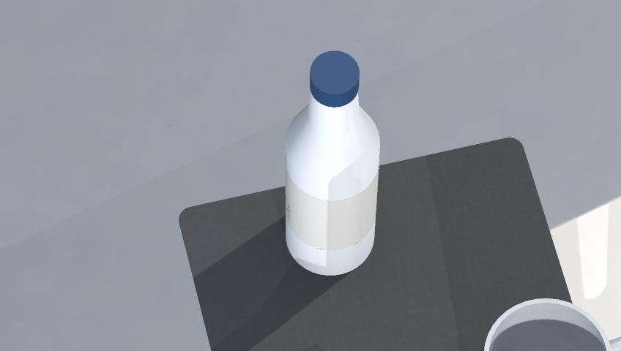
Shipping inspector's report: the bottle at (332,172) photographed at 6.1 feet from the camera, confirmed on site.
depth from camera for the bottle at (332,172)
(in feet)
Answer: 6.1 feet
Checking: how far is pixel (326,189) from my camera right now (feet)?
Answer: 6.1 feet
